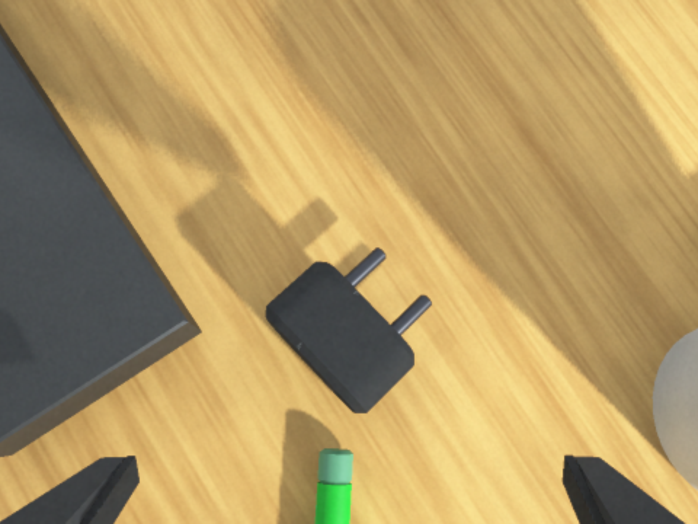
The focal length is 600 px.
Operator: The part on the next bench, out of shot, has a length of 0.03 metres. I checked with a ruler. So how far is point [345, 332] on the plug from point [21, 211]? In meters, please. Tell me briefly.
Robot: The direct distance between point [345, 332] on the plug and point [21, 211] works out to 0.09 metres.
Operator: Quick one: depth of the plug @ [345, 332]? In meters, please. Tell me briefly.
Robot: The plug @ [345, 332] has a depth from the camera of 0.16 metres.
